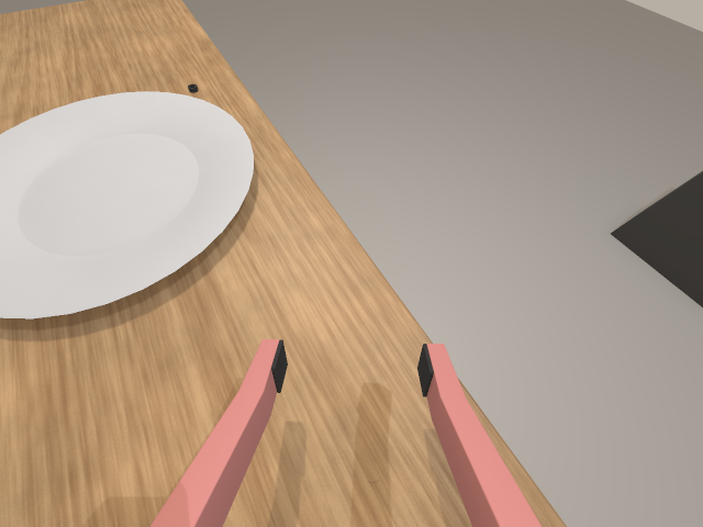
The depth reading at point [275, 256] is 8.9 inches.
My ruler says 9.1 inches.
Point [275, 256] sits 9.1 inches from the camera.
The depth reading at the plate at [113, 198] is 9.9 inches.
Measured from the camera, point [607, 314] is 46.7 inches away.
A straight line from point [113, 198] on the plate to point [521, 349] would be 51.5 inches long.
